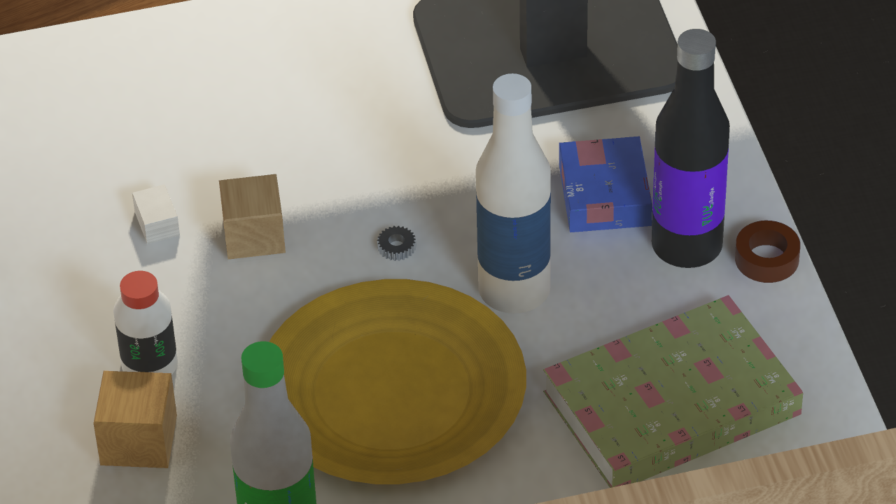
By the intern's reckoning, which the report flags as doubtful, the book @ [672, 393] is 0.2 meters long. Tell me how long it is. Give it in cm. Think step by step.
Depth ≈ 251.7 cm
Edges: (573, 433), (771, 350)
Apparent size = √((771 - 573)² + (433 - 350)²) = 215 px
Focal length ≈ 3160 px
Actual size = depth · apparent size / focal length = 251.7 · 215 / 3160 = 17.1 cm
